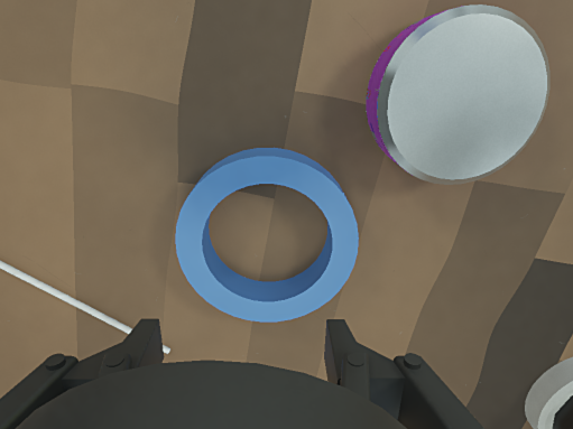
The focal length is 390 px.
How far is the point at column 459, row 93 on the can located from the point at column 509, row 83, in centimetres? 2.4
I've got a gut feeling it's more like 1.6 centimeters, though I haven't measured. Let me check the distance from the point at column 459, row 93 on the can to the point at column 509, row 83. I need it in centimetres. 2.4
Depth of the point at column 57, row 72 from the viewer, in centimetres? 21.4
